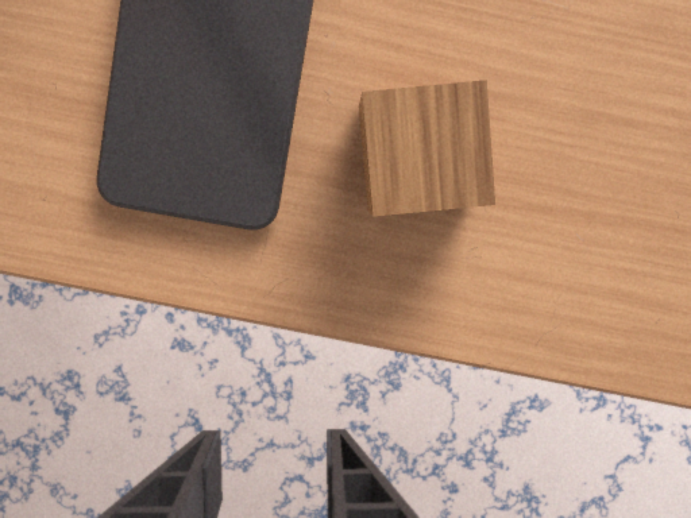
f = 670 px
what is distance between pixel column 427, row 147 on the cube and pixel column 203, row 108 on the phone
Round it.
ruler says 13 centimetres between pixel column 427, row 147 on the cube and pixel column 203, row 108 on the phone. 13 centimetres
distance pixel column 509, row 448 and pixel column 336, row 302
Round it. Around 131 centimetres
